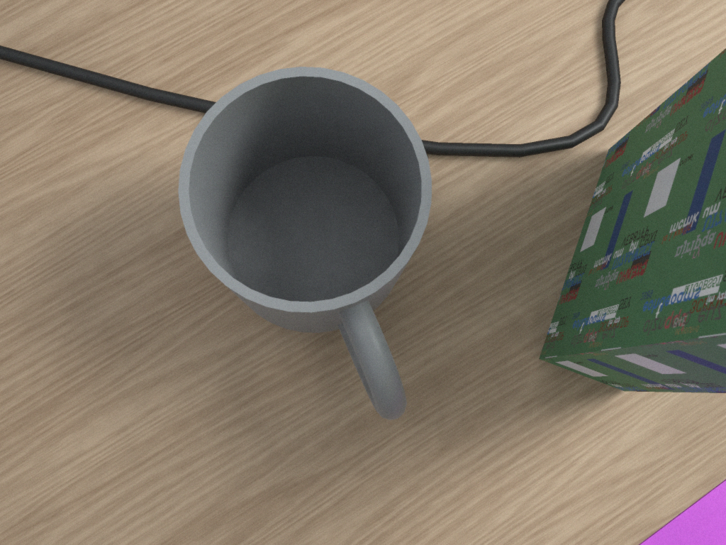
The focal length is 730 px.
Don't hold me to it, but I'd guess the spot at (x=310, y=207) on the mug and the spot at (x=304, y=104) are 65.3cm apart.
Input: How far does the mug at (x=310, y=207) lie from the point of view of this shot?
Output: approx. 28.6cm
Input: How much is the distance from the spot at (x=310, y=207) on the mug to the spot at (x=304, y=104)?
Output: approx. 5.8cm
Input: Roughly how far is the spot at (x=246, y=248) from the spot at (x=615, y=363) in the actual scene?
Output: approx. 14.1cm
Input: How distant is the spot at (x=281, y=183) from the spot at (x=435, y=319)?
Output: approx. 8.1cm
